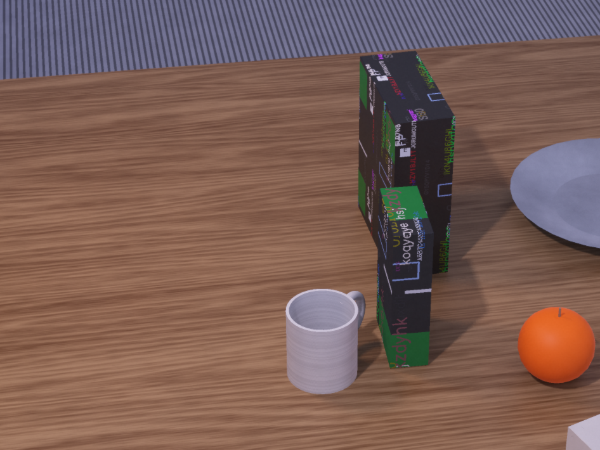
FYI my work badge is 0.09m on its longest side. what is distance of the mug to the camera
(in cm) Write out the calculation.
Real size ≈ 10.7 cm
Edge pixels: (325, 289), (325, 393)
Apparent size = 393 - 289 = 104 px
Focal length ≈ 1580 px
Depth = focal length × real size / apparent size = 1580 × 10.7 / 104 = 162.6 cm
